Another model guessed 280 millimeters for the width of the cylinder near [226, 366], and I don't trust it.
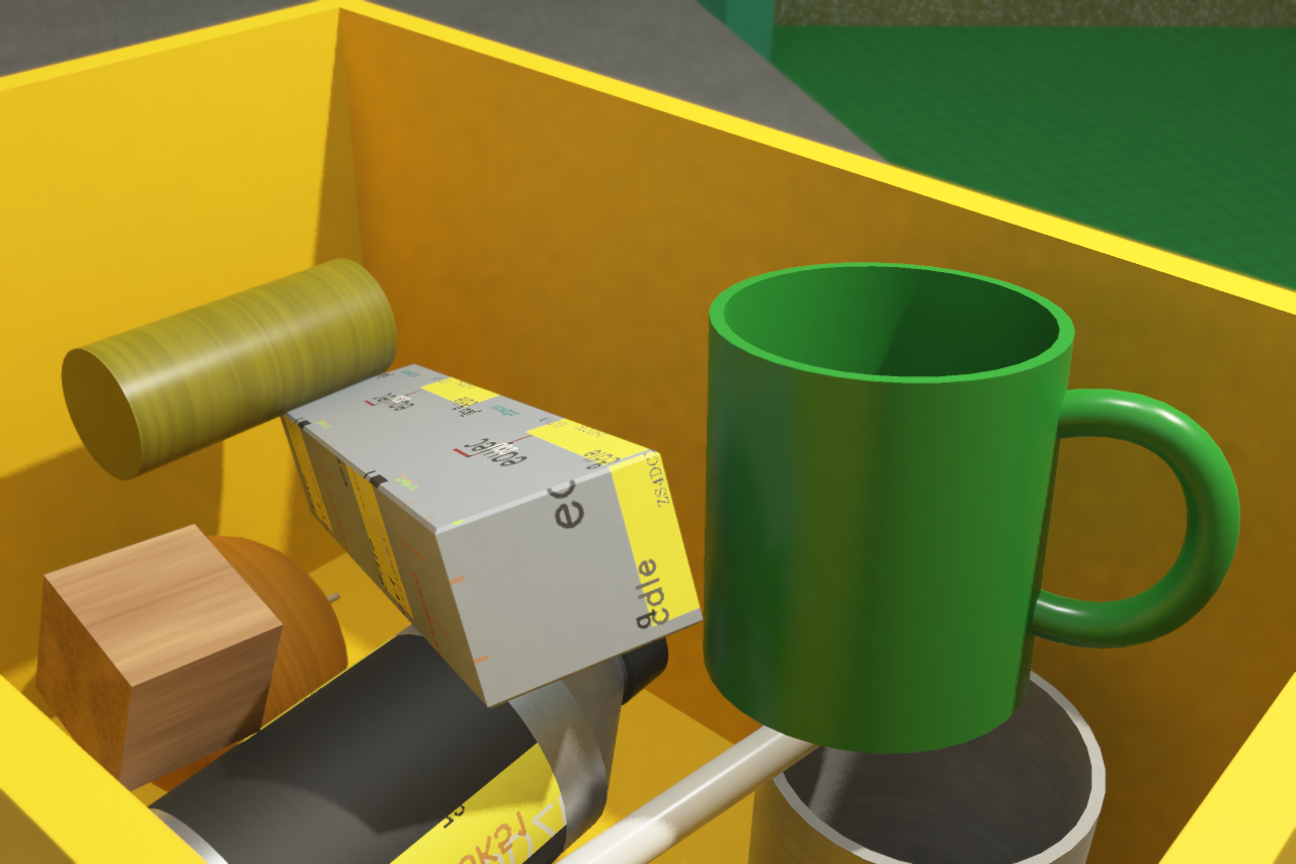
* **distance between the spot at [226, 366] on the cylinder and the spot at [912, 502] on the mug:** 211 millimeters
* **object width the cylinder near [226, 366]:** 38 millimeters
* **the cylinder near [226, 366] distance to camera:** 394 millimeters
